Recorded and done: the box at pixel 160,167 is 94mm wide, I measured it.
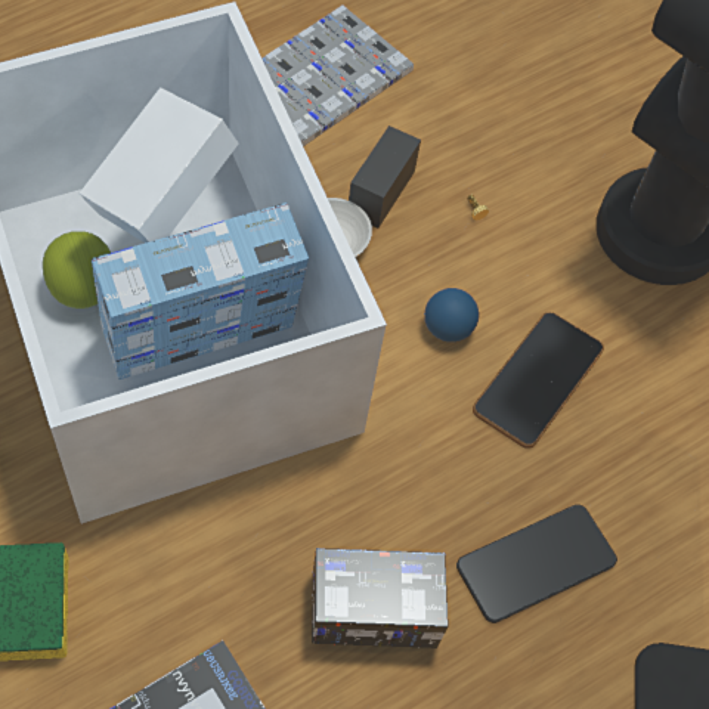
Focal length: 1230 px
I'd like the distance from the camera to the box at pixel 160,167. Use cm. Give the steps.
True span = 9.4 cm (your figure)
Edges: (121, 137), (198, 195)
Span in pixels = sqrt((198 - 121)^2 + (195 - 137)^2) = 96 px
Distance = focal length * true span / span in pixels = 1230 * 9.4 / 96 = 120.4 cm
